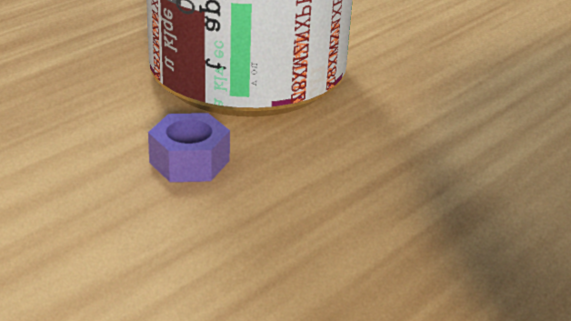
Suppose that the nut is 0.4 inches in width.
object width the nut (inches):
0.4
